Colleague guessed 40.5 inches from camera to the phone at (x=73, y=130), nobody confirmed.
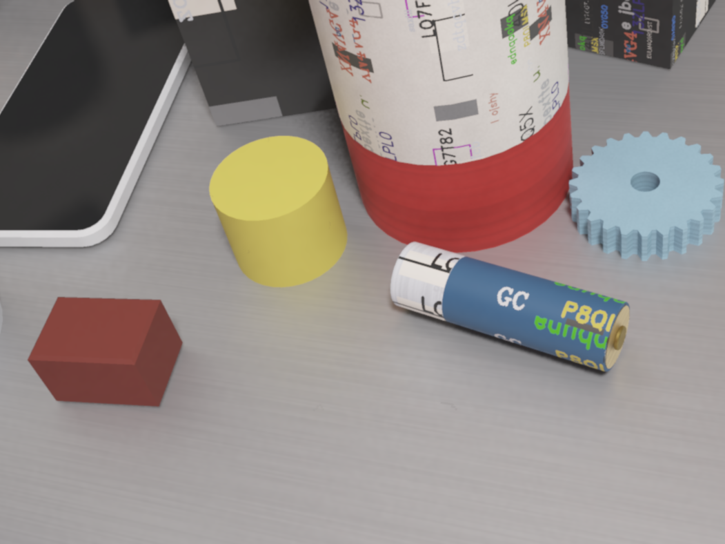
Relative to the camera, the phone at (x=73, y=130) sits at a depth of 16.5 inches.
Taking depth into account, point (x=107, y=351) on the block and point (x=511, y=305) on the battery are 4.8 inches apart.
